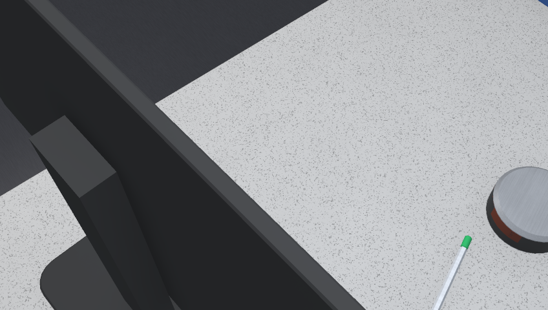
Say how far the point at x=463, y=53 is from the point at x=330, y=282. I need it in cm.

62.7 centimetres

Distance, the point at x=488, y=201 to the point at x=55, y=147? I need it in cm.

45 centimetres

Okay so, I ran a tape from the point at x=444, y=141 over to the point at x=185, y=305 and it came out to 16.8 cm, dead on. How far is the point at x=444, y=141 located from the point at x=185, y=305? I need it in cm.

16.8 centimetres

